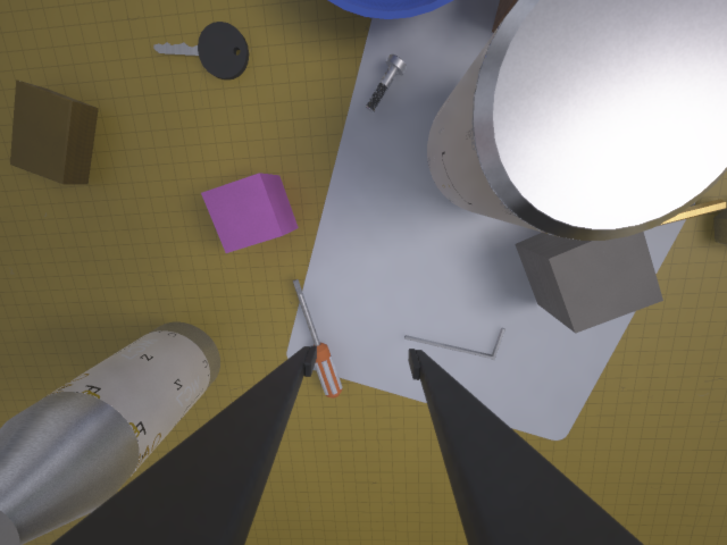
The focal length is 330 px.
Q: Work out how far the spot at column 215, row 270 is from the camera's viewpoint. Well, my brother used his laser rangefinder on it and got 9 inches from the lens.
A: 9 inches
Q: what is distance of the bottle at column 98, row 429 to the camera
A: 6 inches
